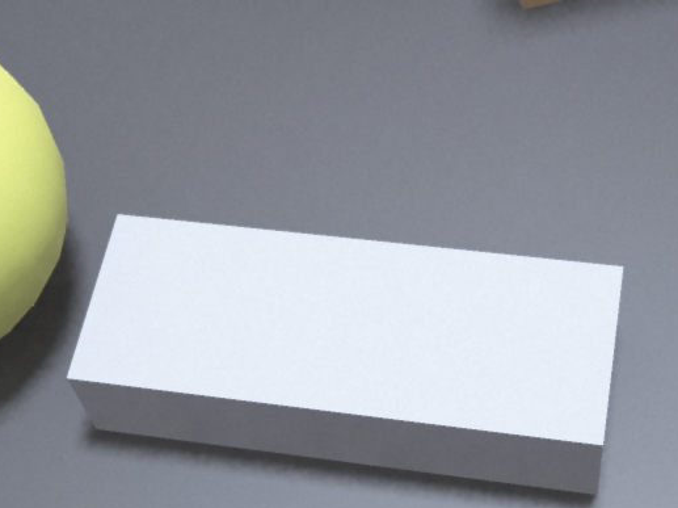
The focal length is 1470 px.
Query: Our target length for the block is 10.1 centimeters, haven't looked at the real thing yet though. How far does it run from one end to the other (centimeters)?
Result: Around 10.8 centimeters long.
